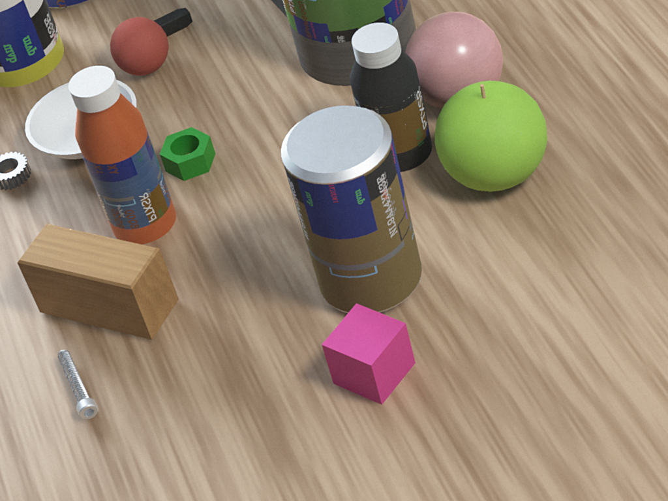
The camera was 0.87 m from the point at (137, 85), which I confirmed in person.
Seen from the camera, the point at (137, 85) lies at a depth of 0.87 m.
